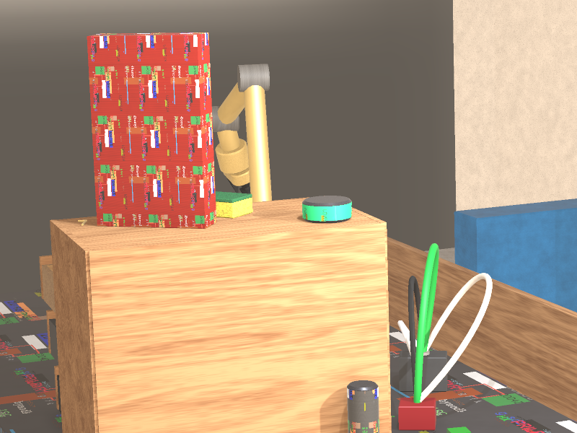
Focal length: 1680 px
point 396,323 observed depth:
396cm.
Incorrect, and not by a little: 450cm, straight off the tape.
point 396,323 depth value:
450cm.
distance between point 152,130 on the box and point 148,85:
9cm.
